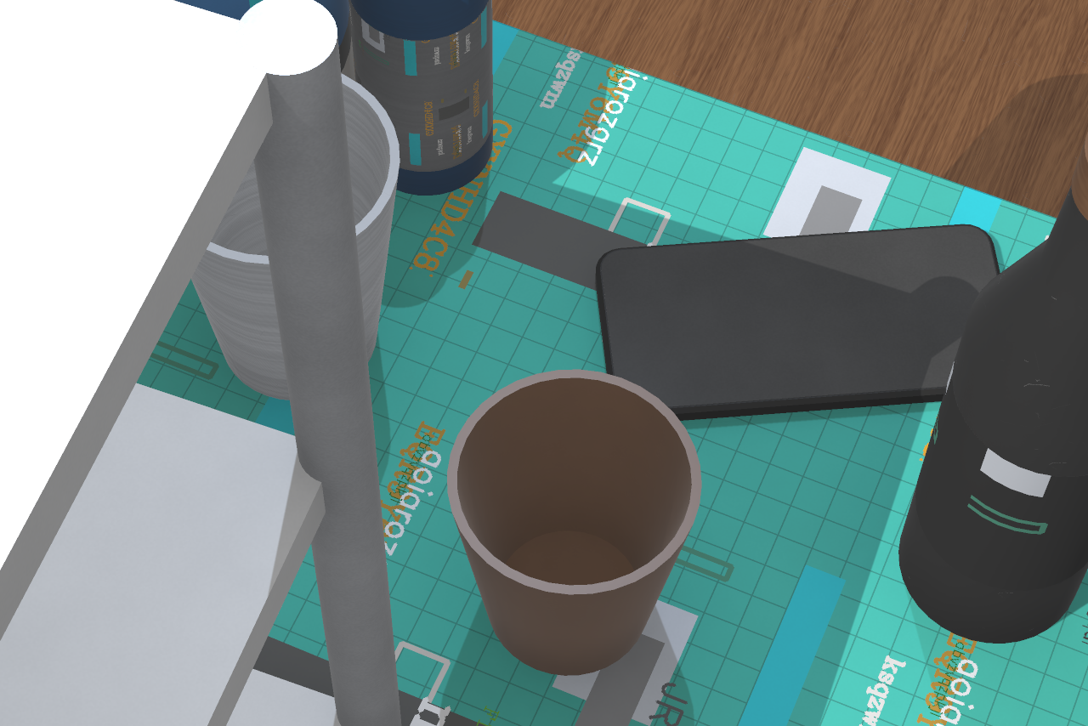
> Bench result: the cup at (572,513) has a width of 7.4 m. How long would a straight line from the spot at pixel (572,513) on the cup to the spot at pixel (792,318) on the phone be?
11.1cm
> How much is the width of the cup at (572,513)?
It looks closer to 7.4cm, so I'd double-check that 7.4 m.
